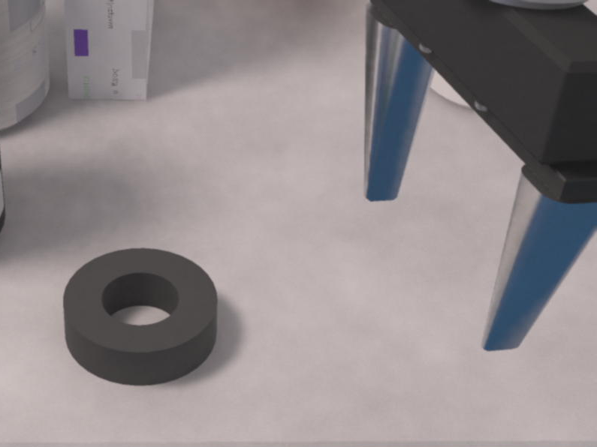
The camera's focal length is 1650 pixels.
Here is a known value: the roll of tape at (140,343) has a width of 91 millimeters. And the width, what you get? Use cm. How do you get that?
True size ≈ 9.1 cm, as given
So the width is 9.1 cm.
